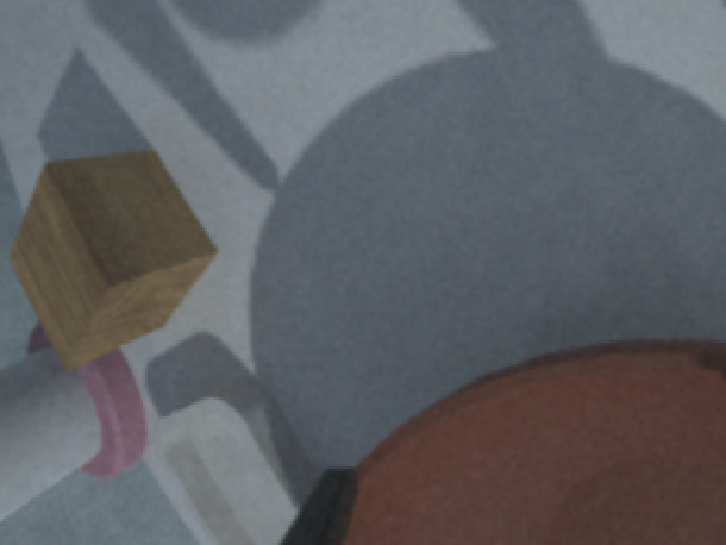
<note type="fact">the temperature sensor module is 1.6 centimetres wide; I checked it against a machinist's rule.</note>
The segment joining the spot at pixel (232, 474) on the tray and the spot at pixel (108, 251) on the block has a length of 11.7 centimetres.
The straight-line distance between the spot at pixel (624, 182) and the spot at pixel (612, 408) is 6.4 centimetres.
